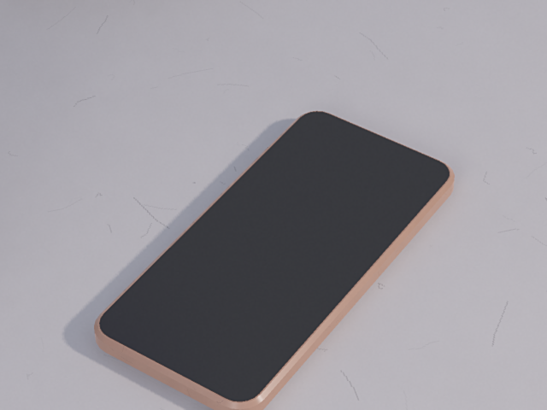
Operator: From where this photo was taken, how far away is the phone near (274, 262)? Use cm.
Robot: 64.9cm.
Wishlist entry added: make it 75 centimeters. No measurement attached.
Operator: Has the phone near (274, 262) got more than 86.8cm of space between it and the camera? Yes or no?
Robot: No.
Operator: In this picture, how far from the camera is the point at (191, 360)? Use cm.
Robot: 61.5cm.
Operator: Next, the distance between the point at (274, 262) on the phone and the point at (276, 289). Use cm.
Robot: 1.4cm.
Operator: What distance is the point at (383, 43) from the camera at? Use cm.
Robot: 75.3cm.
